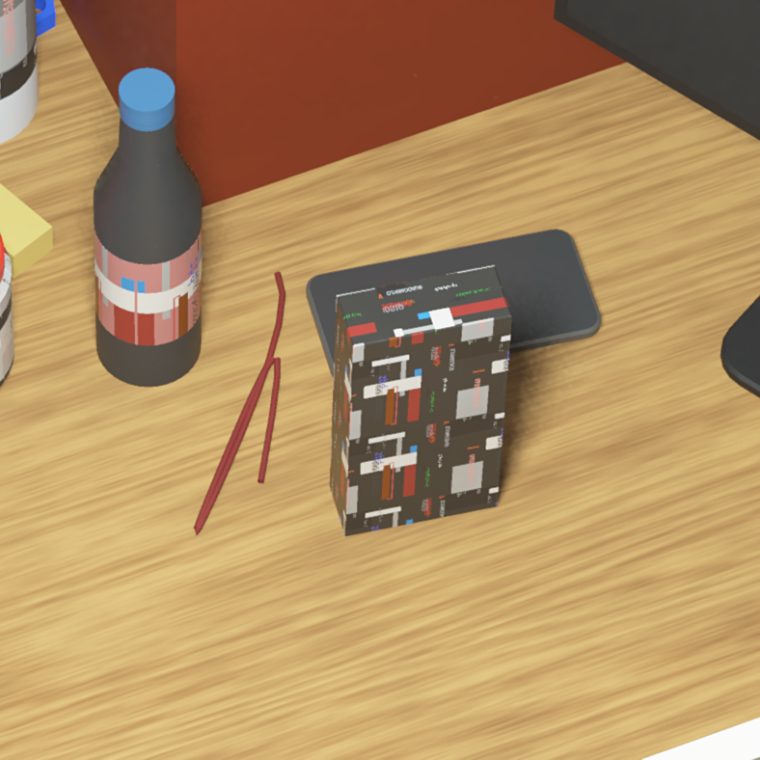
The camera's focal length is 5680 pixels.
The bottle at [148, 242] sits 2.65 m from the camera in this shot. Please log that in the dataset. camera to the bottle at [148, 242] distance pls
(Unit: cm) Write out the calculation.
Distance from the camera ≈ 265.0 cm (your figure)
Answer: 265.0 cm
